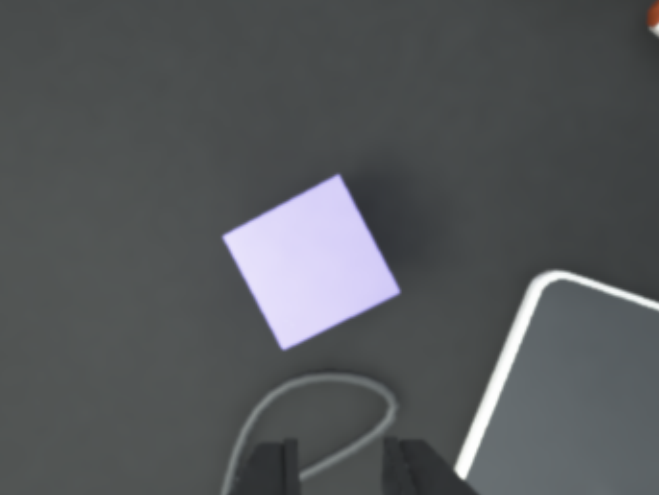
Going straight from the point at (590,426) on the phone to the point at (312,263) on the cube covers 13.1 cm.
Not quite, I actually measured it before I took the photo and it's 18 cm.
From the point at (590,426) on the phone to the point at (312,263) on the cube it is 18 cm.
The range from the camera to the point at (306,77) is 28.4 cm.
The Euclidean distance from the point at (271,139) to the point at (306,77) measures 3.9 cm.
